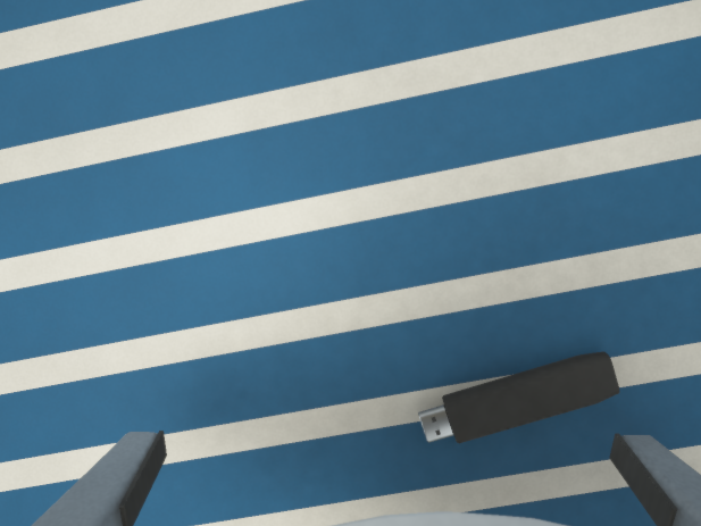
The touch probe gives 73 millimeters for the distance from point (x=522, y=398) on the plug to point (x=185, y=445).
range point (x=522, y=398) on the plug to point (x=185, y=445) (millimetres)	73
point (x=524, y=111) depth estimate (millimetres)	100
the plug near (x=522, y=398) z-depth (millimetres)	102
